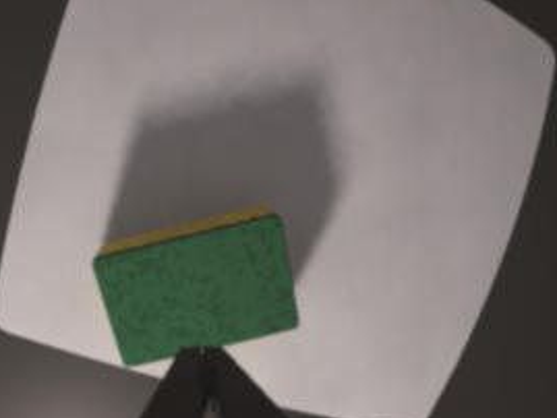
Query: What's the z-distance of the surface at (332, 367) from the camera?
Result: 339 millimeters
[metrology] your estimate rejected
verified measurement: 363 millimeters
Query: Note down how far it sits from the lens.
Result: 363 millimeters
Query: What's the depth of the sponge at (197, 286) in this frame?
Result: 285 millimeters
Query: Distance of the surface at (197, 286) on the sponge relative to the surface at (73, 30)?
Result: 194 millimeters
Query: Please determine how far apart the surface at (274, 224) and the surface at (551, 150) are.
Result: 281 millimeters
